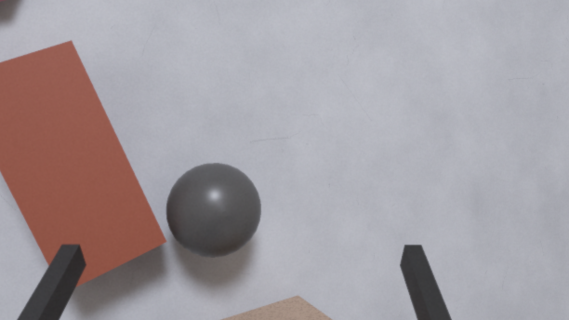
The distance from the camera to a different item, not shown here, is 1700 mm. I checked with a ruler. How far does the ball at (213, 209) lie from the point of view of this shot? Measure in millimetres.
I'd estimate 175 mm.
